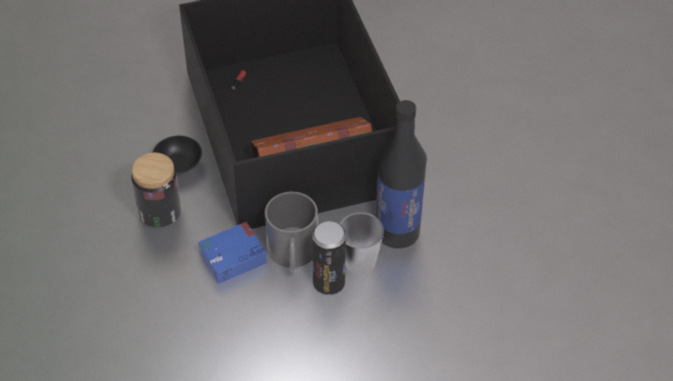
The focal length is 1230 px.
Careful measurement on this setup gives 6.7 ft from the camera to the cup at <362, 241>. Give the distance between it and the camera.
6.7 ft.
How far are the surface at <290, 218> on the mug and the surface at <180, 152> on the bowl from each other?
Roughly 0.9 ft.
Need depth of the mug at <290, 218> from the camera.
Roughly 6.8 ft.
